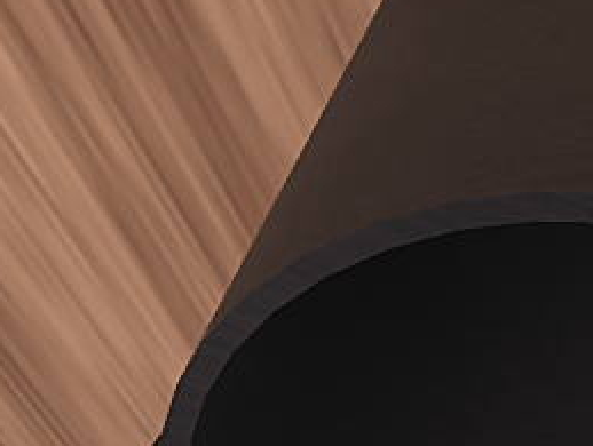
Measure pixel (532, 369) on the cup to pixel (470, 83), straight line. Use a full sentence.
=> As the crow flies, pixel (532, 369) on the cup to pixel (470, 83) is 7.4 centimeters.
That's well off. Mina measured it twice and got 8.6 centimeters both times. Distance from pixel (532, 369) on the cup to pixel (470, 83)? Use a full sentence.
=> From pixel (532, 369) on the cup to pixel (470, 83) it is 8.6 centimeters.
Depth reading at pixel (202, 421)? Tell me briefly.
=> The depth at pixel (202, 421) is 13.1 centimeters.
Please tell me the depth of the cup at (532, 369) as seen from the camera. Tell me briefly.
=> The depth of the cup at (532, 369) is 19.9 centimeters.
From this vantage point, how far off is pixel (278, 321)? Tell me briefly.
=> The camera sees pixel (278, 321) at a depth of 16.4 centimeters.
